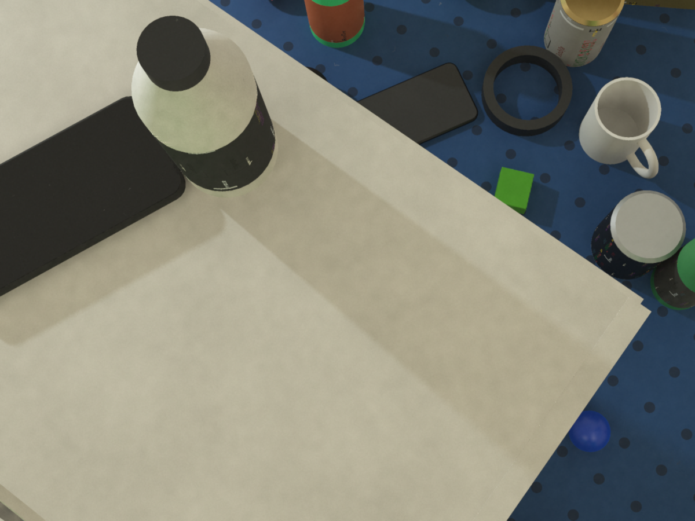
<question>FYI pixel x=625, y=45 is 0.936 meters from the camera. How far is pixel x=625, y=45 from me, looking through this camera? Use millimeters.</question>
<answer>936 mm</answer>
